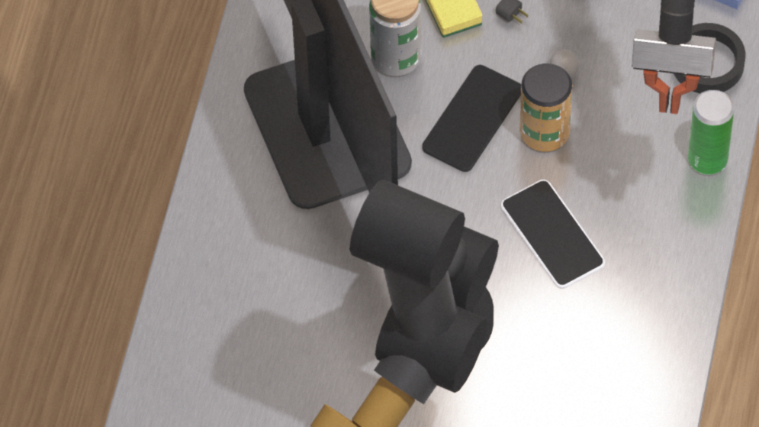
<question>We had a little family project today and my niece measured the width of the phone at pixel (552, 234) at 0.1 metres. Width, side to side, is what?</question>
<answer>0.1 metres</answer>
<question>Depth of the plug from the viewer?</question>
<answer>approx. 6.91 metres</answer>
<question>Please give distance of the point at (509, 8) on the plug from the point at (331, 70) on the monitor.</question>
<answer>approx. 0.5 metres</answer>
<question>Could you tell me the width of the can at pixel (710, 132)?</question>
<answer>approx. 0.07 metres</answer>
